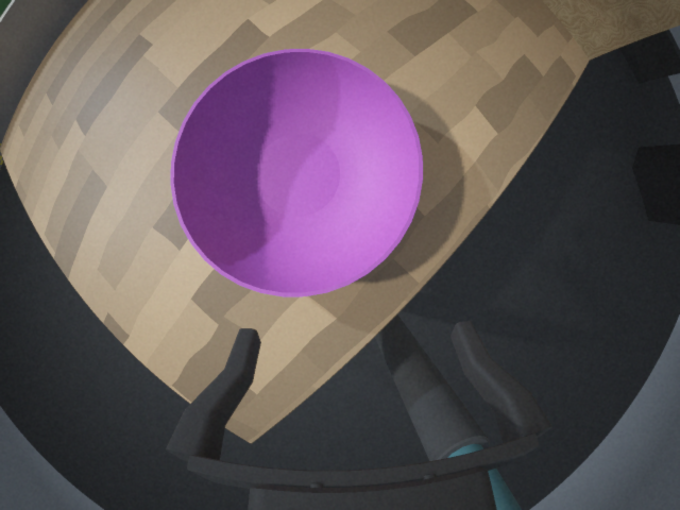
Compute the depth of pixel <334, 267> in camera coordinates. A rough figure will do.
around 21 centimeters
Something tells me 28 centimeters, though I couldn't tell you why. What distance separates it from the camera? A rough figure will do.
around 21 centimeters
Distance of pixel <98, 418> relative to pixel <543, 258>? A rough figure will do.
around 299 centimeters
